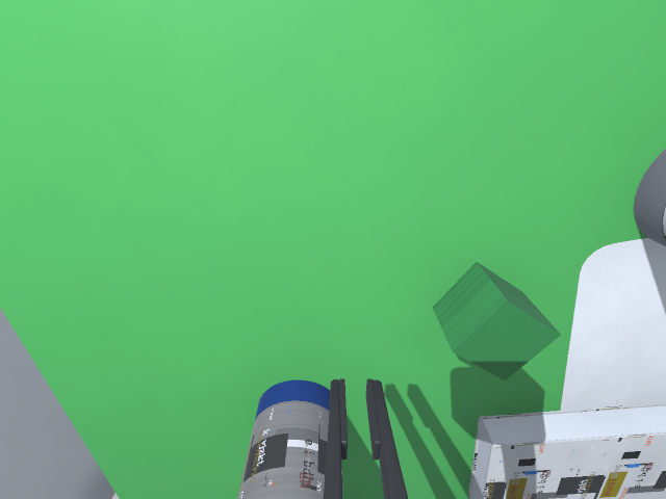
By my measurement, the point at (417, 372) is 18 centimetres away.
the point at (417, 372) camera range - 18 centimetres.
